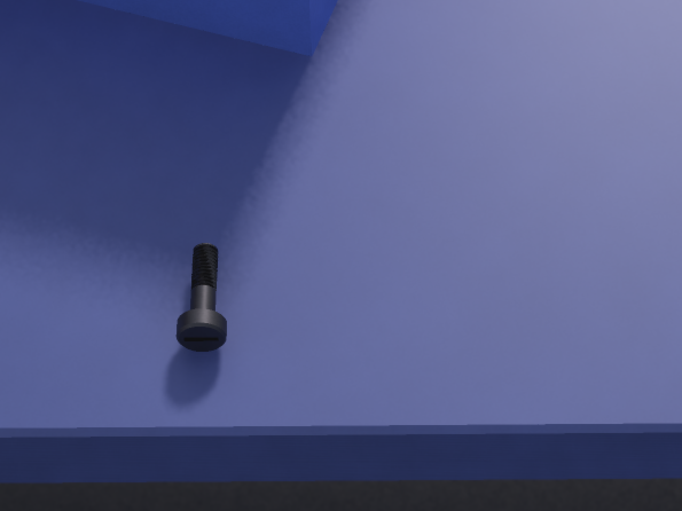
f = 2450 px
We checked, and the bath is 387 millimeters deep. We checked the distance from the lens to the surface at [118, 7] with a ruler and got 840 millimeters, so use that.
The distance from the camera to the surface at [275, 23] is 819 millimeters.
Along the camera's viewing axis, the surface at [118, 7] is 840 millimeters out.
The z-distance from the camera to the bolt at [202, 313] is 745 millimeters.
